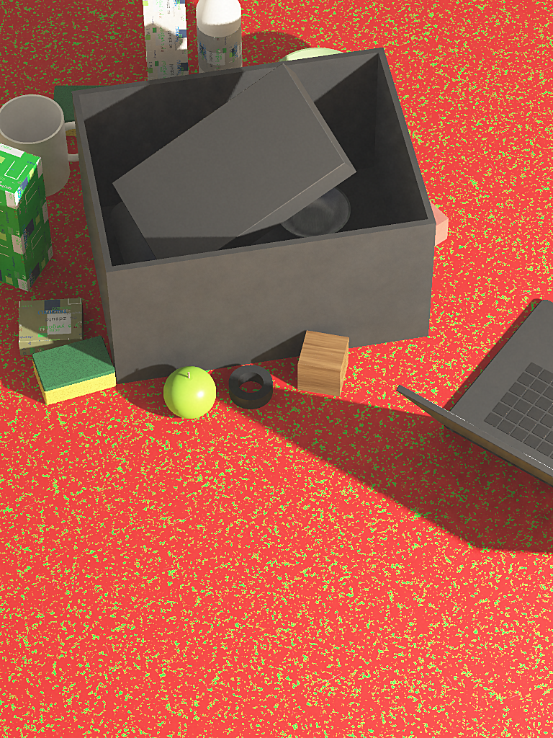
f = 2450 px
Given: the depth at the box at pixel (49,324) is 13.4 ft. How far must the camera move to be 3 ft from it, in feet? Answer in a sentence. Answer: That would be 10.4 ft.
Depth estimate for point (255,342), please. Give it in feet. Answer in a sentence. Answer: Along the camera's viewing axis, point (255,342) is 13.2 ft out.
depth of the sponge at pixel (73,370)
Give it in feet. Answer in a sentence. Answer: The distance between the lens and the sponge at pixel (73,370) is 13.2 ft.
